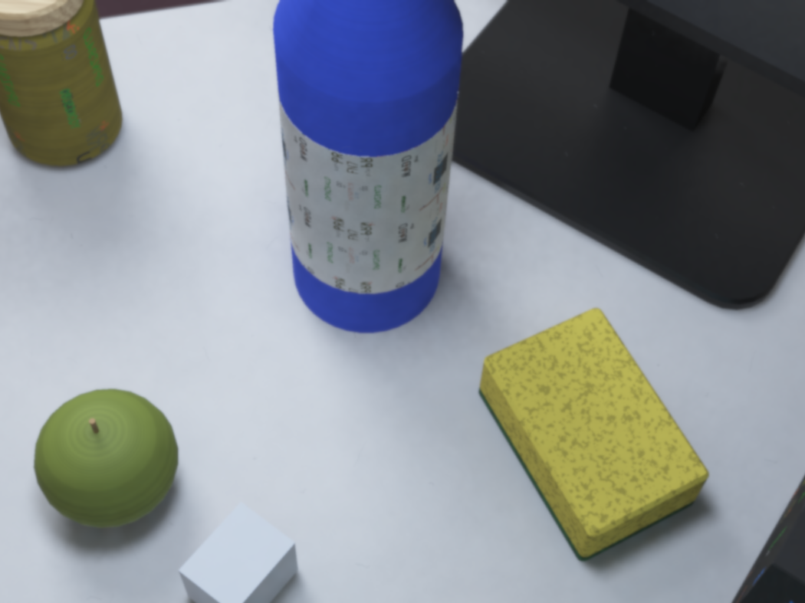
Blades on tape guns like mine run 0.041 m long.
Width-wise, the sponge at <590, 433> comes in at 0.073 m.
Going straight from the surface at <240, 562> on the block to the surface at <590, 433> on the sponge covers 0.168 m.
